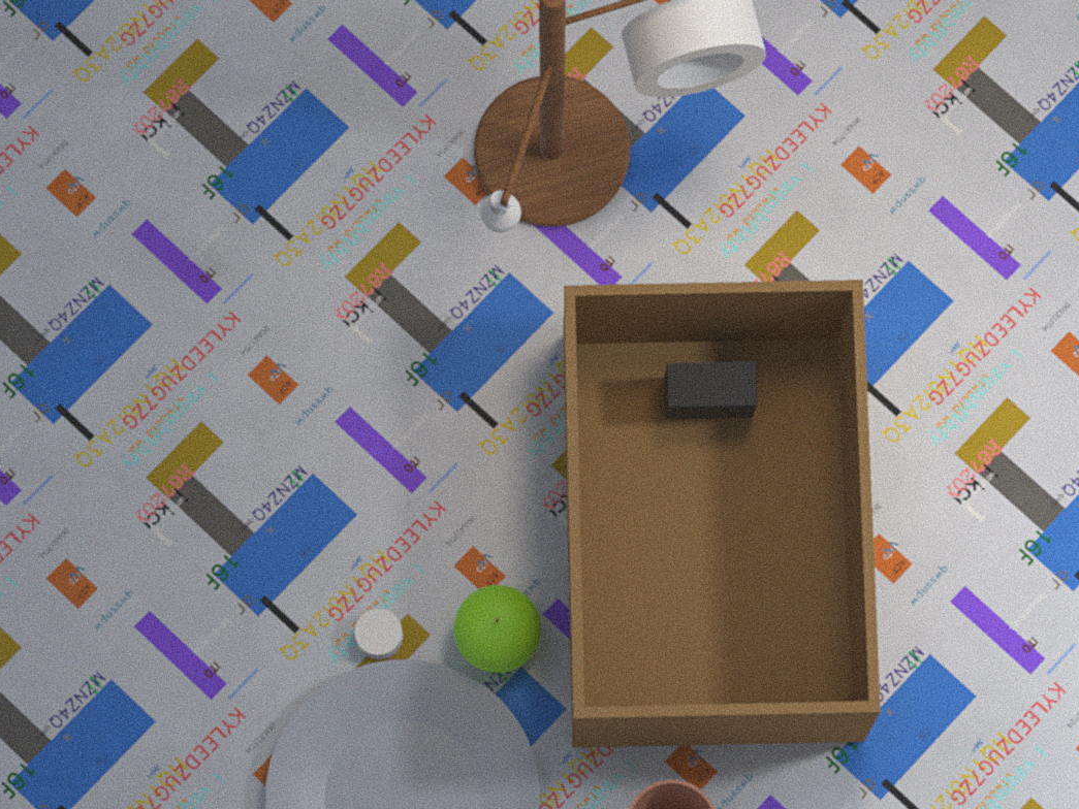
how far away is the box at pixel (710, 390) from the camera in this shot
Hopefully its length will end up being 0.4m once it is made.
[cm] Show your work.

Real size ~ 8.2 cm
Opposite edges: (664, 391), (756, 389)
Size in the image = sqrt((756 - 664)**2 + (391 - 389)**2) = 92 px
Focal length ~ 3730 px
Distance from the camera = focal length * real size / size in the image = 3730 * 8.2 / 92 = 332.5 cm
